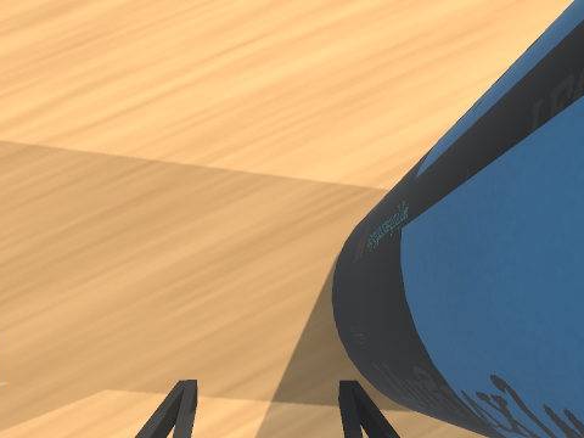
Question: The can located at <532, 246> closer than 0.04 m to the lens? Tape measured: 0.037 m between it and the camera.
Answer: Yes

